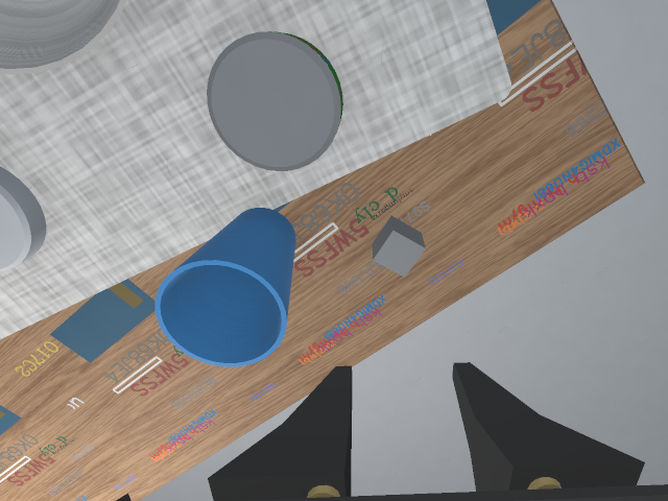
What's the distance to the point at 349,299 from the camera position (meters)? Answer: 0.372
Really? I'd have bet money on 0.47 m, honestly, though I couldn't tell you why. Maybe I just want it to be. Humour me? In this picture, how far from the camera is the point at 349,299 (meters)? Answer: 0.372
